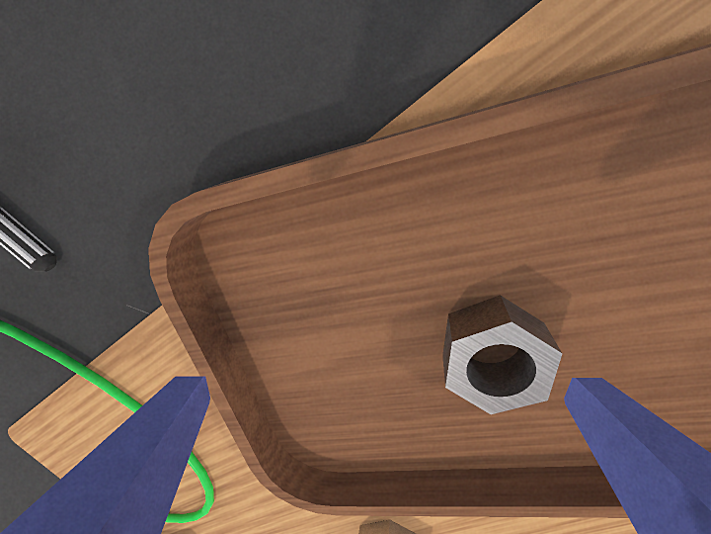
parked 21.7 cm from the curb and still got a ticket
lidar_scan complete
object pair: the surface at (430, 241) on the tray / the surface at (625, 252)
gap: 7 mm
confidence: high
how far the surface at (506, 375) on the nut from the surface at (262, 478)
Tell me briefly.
13.8 cm
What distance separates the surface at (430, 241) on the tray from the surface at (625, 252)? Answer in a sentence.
I think there's been a mix-up: it looks like 7 cm, not 7 mm.
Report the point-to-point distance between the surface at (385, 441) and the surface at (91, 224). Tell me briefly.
18.5 cm or so.
